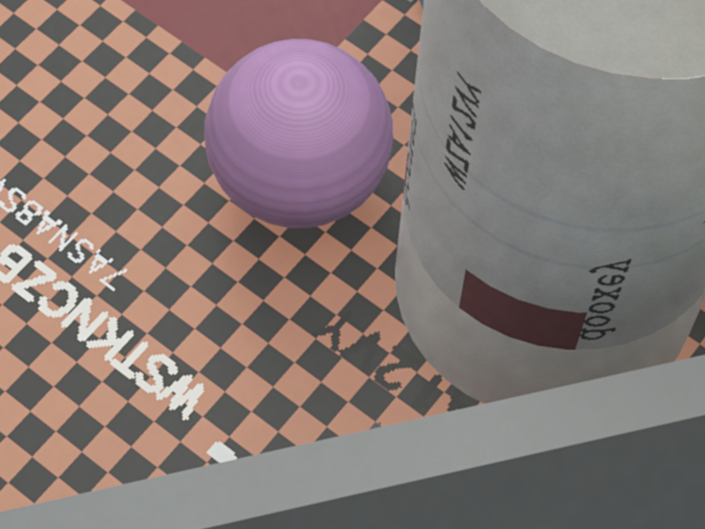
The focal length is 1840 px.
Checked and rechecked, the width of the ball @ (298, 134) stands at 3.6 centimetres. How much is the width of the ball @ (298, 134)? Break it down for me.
True span = 3.6 cm (given)
There's nothing to calculate: the width is 3.6 cm.
